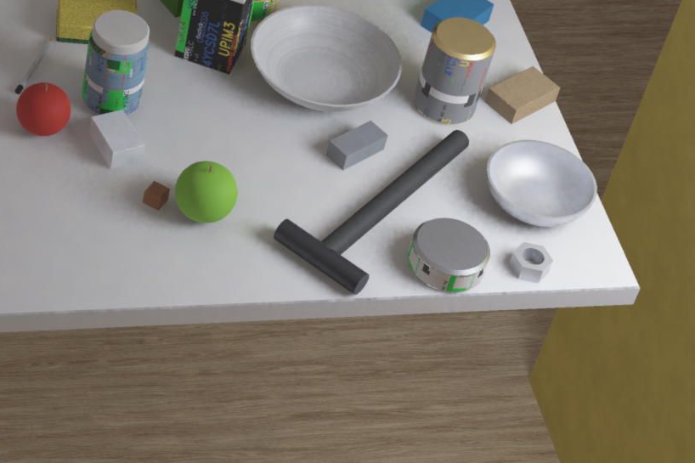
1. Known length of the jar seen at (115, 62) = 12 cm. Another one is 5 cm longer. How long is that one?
17 cm
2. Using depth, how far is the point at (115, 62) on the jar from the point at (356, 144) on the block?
roughly 30 cm
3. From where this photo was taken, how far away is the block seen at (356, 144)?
roughly 224 cm
